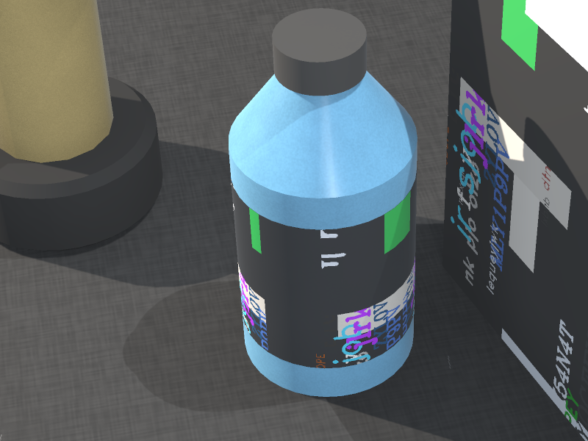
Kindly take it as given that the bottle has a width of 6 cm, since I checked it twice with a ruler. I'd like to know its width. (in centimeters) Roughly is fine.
6 cm.

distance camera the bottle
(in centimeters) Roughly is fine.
48 cm.

